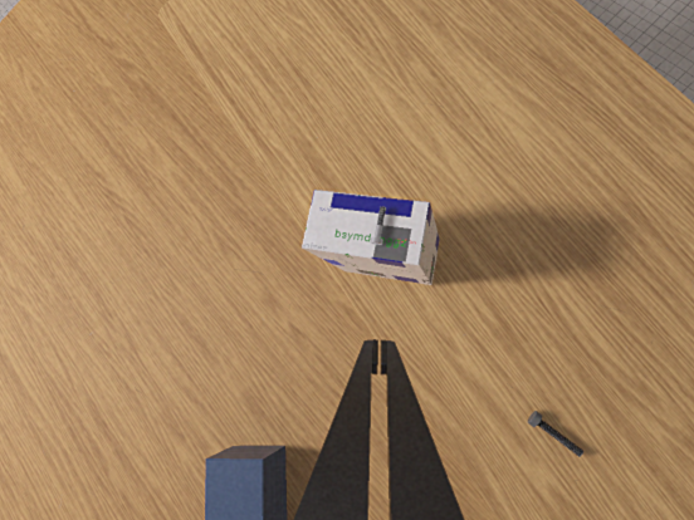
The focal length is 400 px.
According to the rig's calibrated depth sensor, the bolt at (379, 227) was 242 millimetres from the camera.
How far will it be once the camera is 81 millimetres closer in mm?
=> That would be 161 millimetres.
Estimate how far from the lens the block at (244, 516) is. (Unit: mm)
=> 301 millimetres.
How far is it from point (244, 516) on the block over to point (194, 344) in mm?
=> I get 155 millimetres.
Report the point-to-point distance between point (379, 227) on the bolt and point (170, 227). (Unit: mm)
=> 264 millimetres
